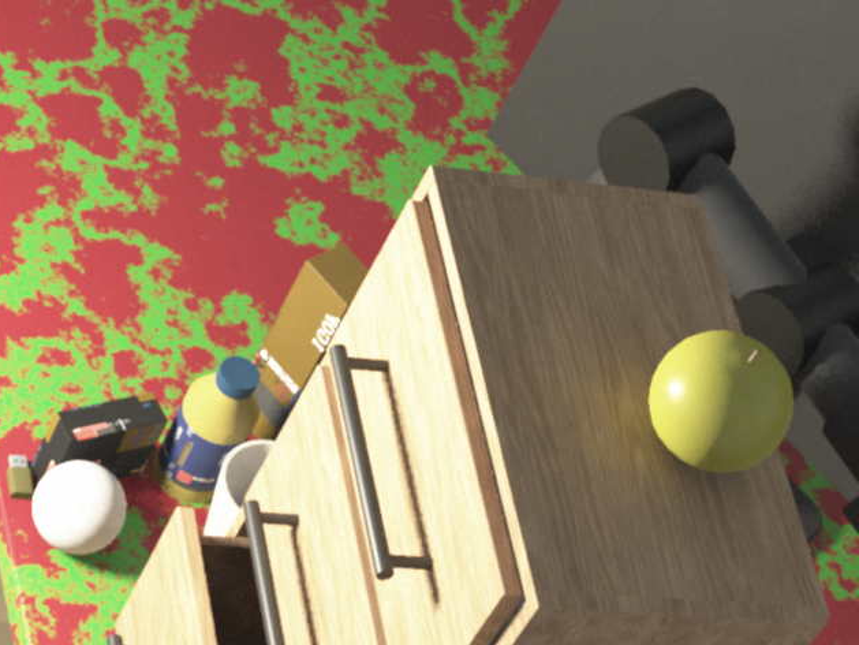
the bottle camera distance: 2.16 meters.
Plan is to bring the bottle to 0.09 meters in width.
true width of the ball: 0.06 meters.
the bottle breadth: 0.05 meters.
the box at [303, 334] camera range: 2.19 meters.
